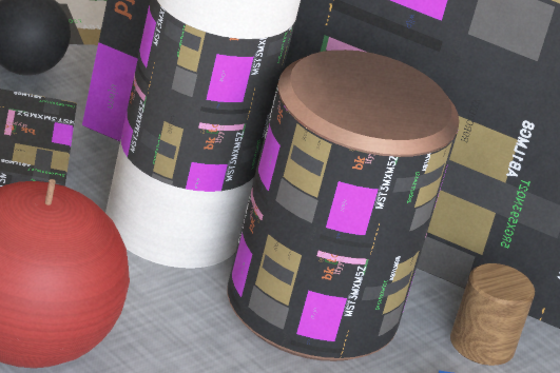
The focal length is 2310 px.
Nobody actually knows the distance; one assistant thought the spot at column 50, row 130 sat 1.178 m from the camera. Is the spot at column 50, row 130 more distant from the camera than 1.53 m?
no
